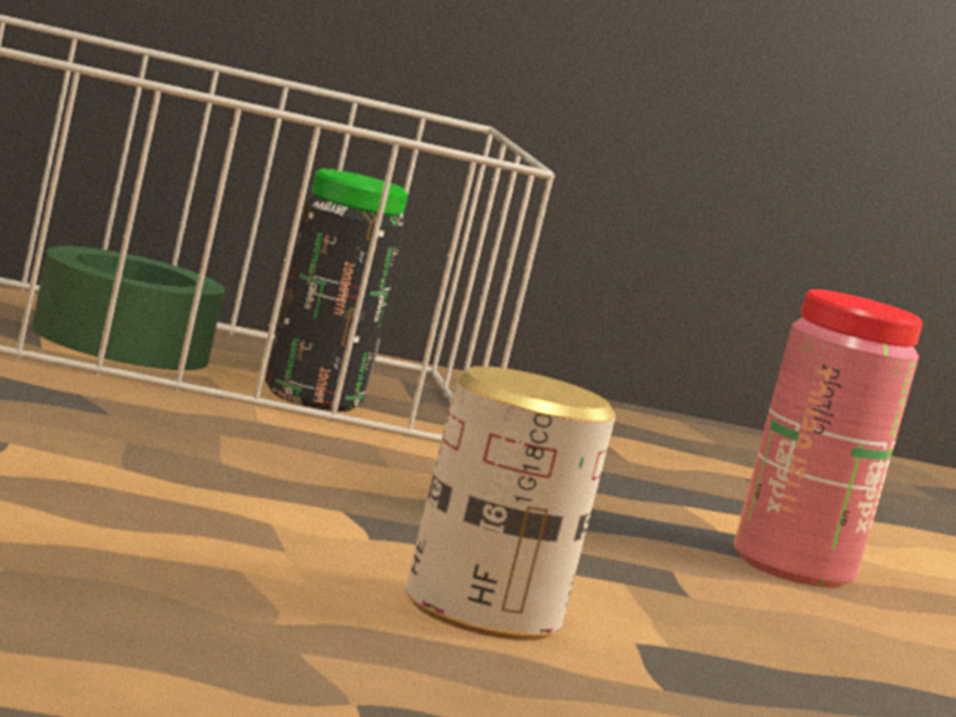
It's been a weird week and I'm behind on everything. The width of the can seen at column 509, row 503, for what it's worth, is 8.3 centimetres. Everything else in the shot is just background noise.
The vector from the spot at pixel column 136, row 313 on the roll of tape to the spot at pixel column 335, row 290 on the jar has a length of 13.7 centimetres.
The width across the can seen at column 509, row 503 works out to 8.3 centimetres.
